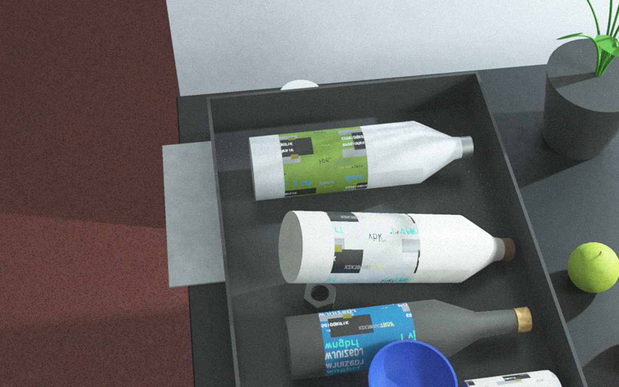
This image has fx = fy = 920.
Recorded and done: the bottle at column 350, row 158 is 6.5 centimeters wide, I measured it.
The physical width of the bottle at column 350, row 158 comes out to 6.5 centimeters.
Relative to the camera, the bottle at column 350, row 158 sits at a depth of 94.1 centimeters.
